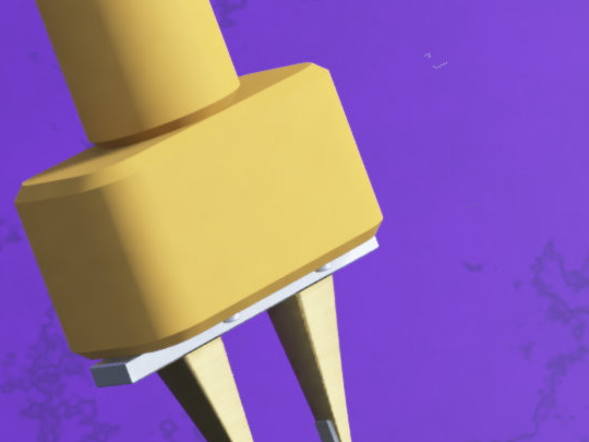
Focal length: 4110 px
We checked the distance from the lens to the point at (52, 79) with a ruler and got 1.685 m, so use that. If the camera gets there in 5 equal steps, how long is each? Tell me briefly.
Going by the figure you gave, it's 0.337 m.
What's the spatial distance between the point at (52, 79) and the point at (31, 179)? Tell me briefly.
From the point at (52, 79) to the point at (31, 179) it is 0.334 m.
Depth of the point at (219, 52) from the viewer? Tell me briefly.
The camera sees the point at (219, 52) at a depth of 1.352 m.
